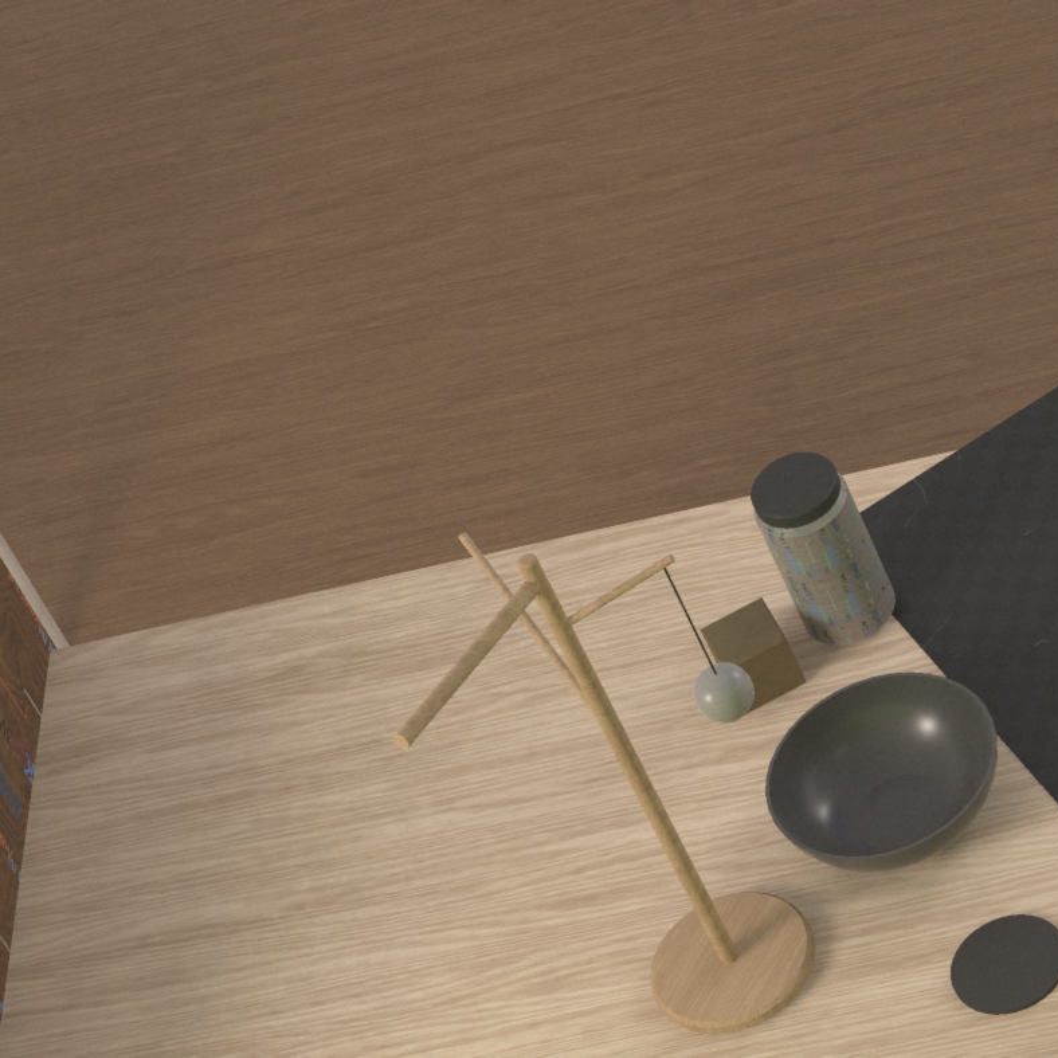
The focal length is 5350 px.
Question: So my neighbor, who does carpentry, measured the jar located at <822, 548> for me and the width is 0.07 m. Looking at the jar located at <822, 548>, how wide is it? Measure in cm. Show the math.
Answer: Physical size ~ 7.0 cm (given)
There's nothing to calculate: the width is 7.0 cm.
